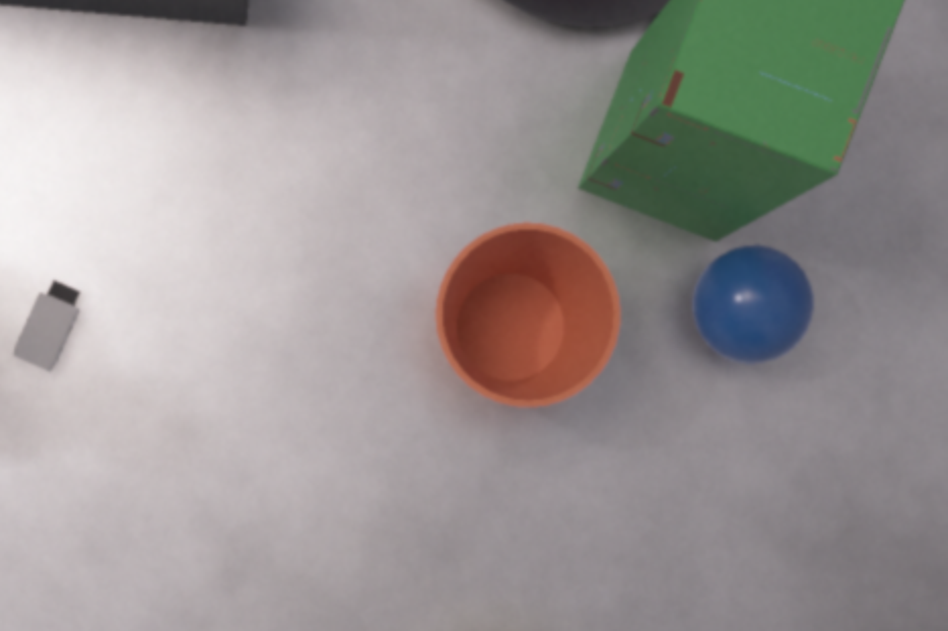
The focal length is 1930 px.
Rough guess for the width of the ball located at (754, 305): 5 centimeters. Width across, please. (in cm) approx. 5.5cm
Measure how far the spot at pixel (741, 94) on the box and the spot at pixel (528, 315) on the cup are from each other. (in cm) approx. 23cm
